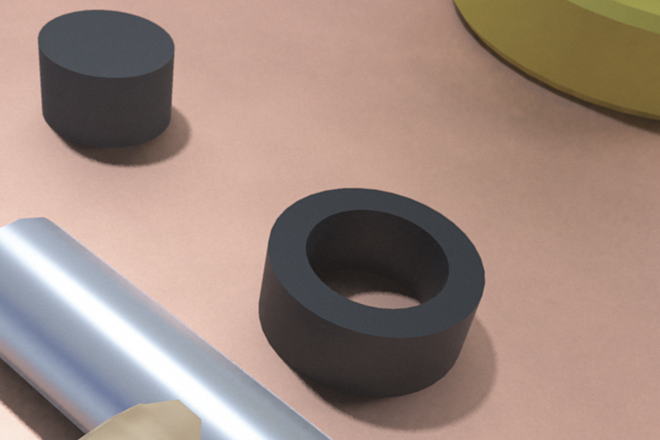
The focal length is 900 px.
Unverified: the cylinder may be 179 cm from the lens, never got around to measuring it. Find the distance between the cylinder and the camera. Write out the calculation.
Real size ≈ 3.4 cm
Endpoints: (40, 78), (172, 78)
Size in the image = 172 - 40 = 132 px
Depth = focal length · real size / size in the image = 900 · 3.4 / 132 = 23.2 cm
